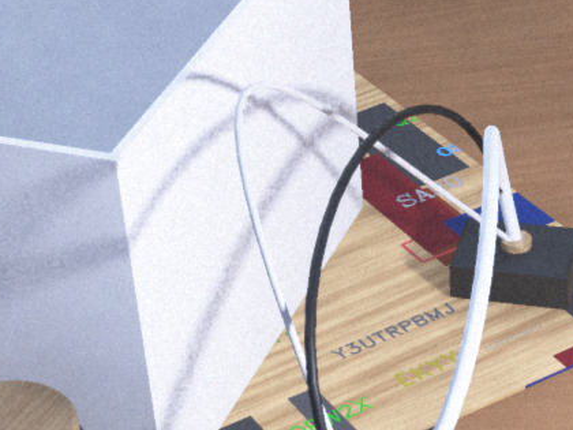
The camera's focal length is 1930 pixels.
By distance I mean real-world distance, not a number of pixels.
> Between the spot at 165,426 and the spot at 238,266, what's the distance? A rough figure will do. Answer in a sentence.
A straight line from the spot at 165,426 to the spot at 238,266 would be 11 centimetres long.
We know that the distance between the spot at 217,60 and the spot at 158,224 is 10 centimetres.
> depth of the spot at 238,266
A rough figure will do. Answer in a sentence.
Along the camera's viewing axis, the spot at 238,266 is 111 centimetres out.
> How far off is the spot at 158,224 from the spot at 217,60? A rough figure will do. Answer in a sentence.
The 3D distance between the spot at 217,60 and the spot at 158,224 comes to 10 centimetres.
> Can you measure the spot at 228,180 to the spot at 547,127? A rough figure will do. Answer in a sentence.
The Euclidean distance from the spot at 228,180 to the spot at 547,127 measures 36 centimetres.
